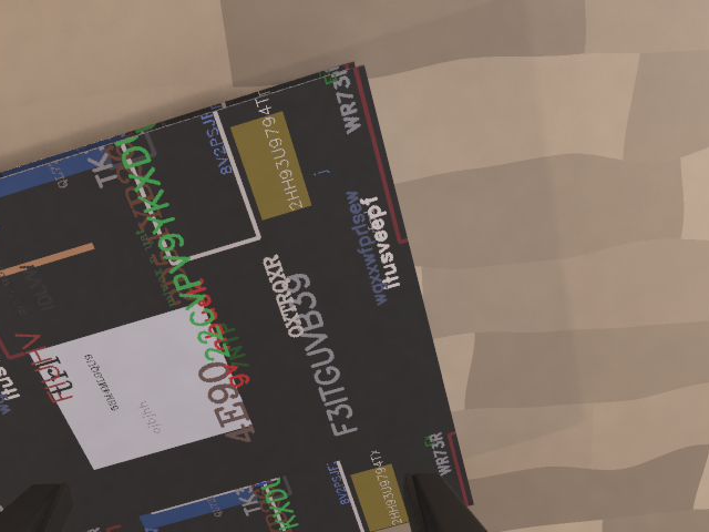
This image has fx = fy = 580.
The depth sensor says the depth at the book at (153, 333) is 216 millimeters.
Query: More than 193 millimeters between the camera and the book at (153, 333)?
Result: yep
